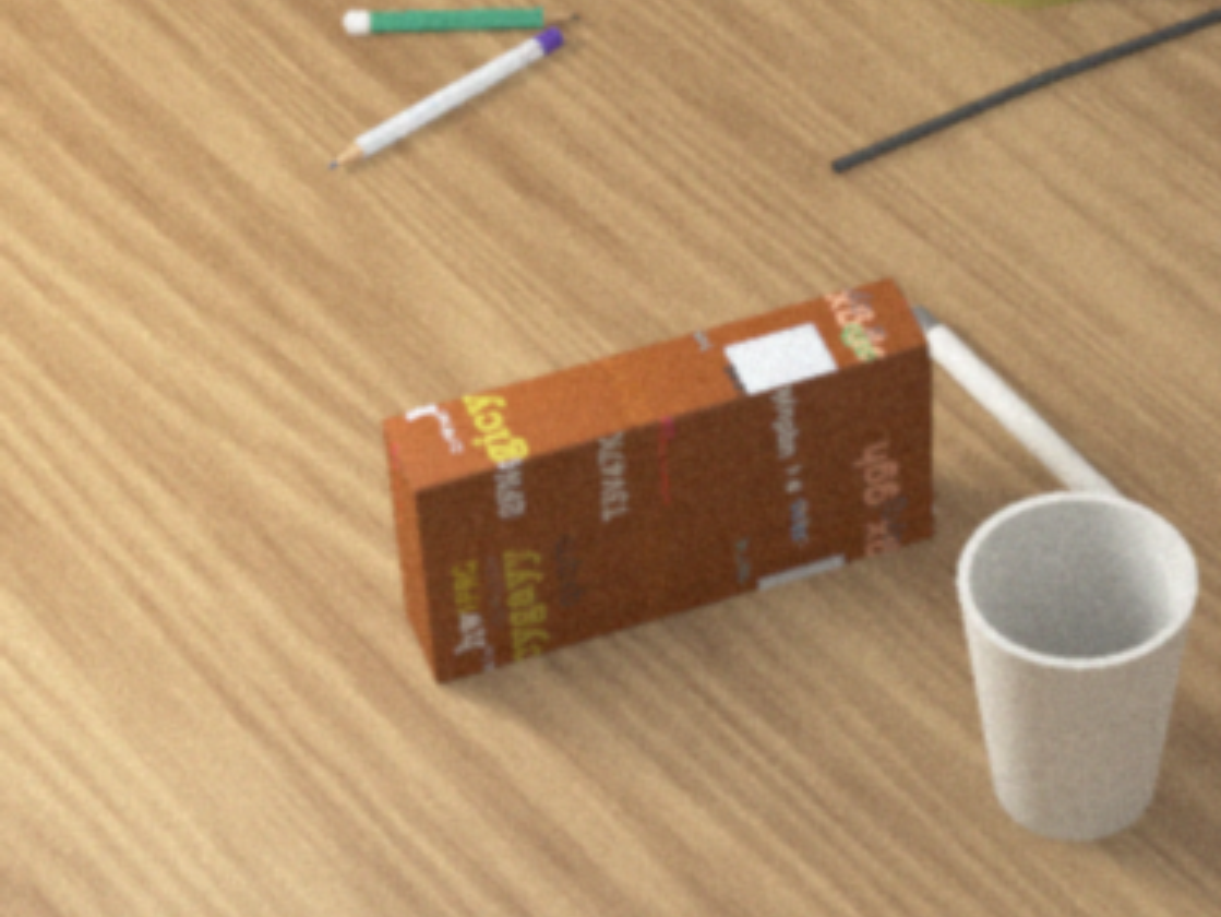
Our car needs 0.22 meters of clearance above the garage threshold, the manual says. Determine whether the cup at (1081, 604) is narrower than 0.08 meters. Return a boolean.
True

